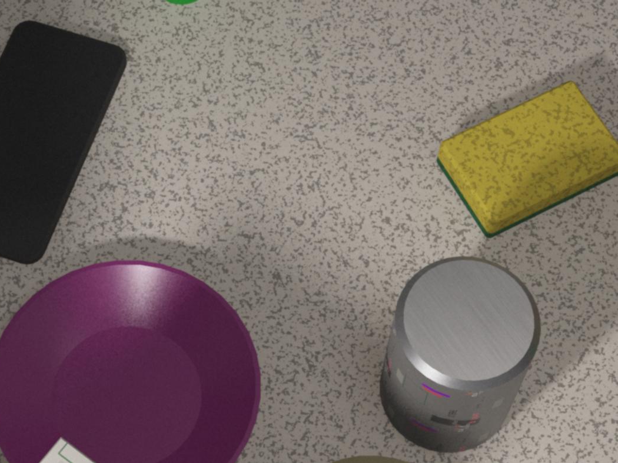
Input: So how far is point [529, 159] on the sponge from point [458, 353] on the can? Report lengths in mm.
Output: Estimated: 188 millimeters.
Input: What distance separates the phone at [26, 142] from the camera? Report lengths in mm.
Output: 981 millimeters from the camera.
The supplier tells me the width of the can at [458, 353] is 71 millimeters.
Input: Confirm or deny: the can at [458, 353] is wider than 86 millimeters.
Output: No
